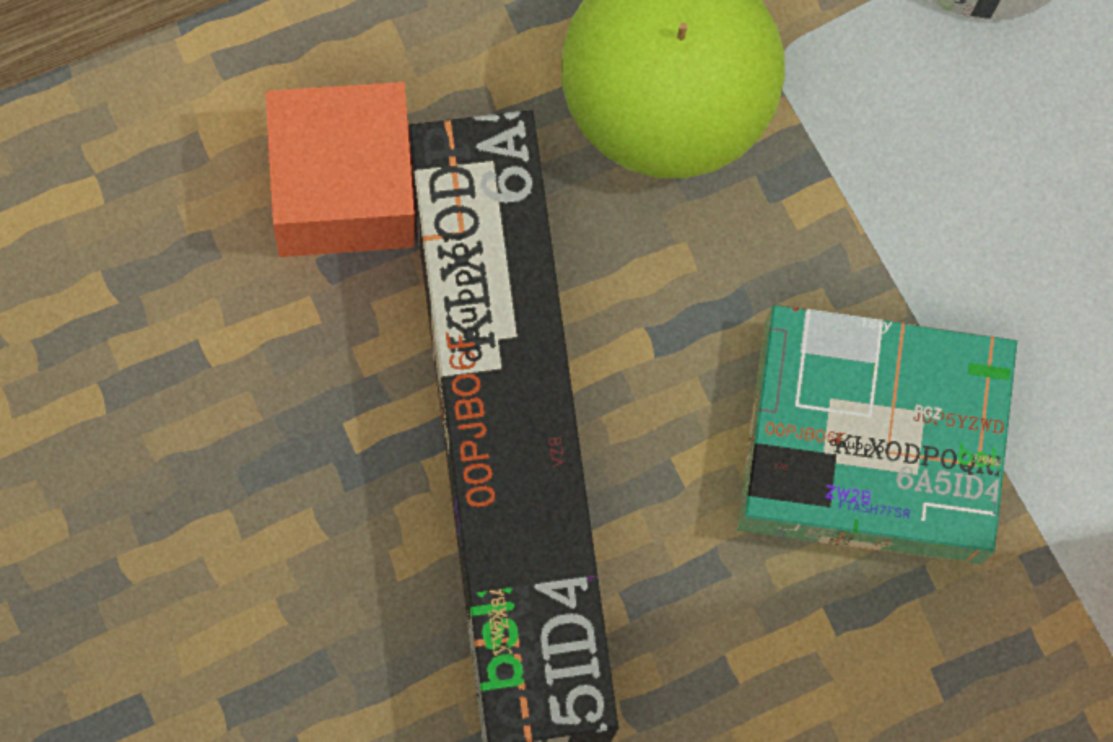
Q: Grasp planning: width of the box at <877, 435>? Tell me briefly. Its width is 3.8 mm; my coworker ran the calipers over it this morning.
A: That 3.8 mm doesn't fit this picture. I'd estimate 78 mm.
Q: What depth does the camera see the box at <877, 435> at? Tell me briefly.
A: It's 1006 mm away.
